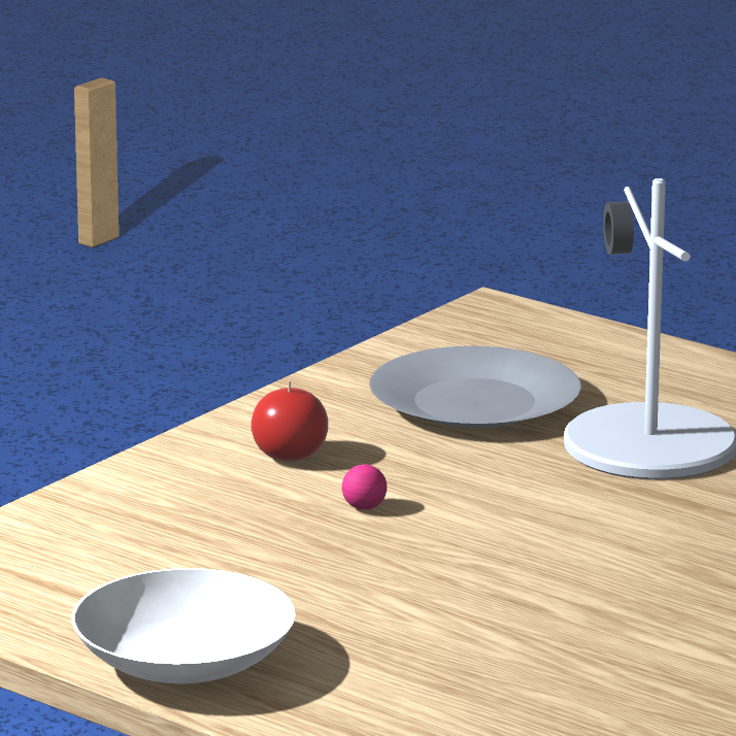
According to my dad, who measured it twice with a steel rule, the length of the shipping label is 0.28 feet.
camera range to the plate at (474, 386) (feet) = 11
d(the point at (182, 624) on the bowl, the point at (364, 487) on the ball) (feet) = 1
